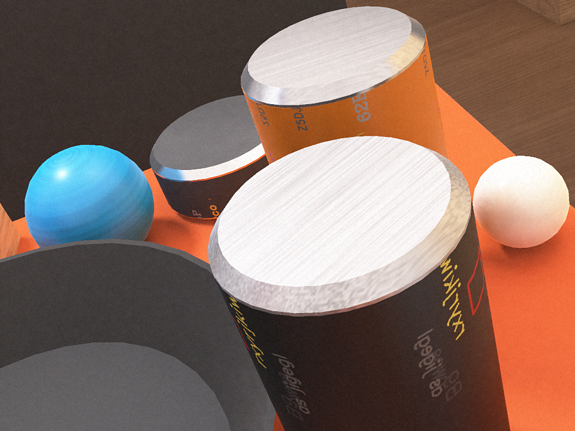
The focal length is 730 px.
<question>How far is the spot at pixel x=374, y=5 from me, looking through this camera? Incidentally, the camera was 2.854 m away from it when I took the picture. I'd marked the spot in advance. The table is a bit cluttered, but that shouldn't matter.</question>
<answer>2.854 m</answer>
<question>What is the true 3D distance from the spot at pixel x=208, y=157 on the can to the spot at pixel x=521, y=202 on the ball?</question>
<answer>0.173 m</answer>
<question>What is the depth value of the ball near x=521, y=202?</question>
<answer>0.301 m</answer>
